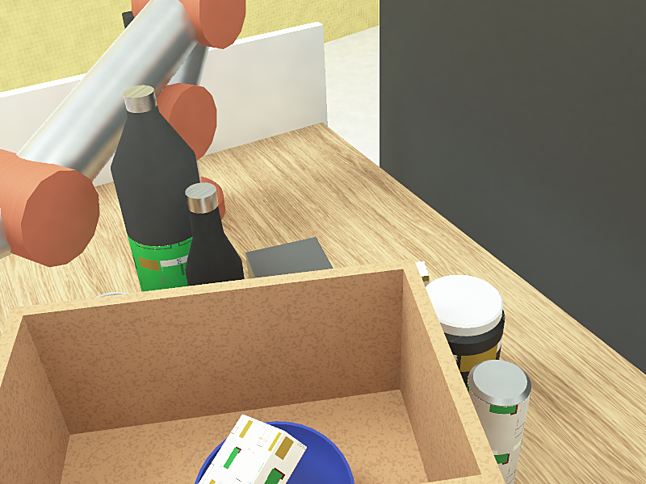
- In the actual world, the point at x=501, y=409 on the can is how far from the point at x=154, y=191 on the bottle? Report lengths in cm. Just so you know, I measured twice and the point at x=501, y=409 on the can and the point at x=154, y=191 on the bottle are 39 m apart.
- Roughly 39cm. The 39 m figure must have the wrong number or unit.
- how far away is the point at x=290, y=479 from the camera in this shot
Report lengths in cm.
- 66cm.
